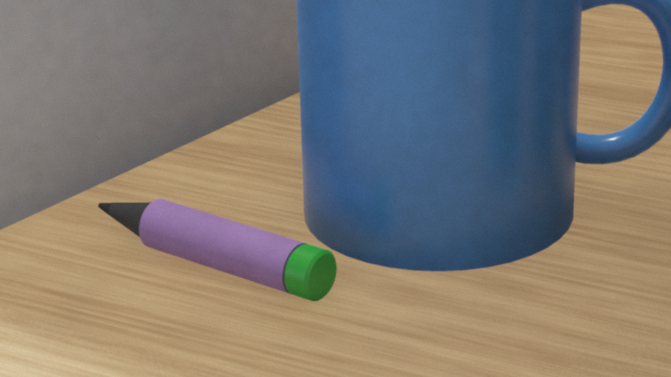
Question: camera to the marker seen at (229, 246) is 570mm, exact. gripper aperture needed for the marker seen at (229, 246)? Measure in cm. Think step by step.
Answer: Distance ≈ 57.0 cm (from the question)
Edge pixels: (208, 266), (224, 218)
Span in the image = √((224 - 208)² + (266 - 218)²) = 51 px
Focal length ≈ 1850 px
Actual span = distance · span in the image / focal length = 57.0 · 51 / 1850 = 1.6 cm
